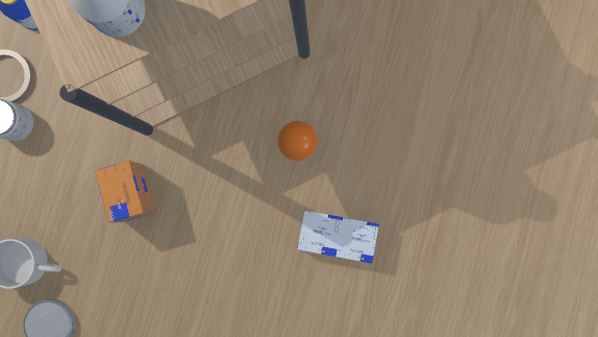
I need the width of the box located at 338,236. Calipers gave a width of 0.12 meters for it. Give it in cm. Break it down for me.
Real size ≈ 12.0 cm (your figure)
Answer: 12.0 cm
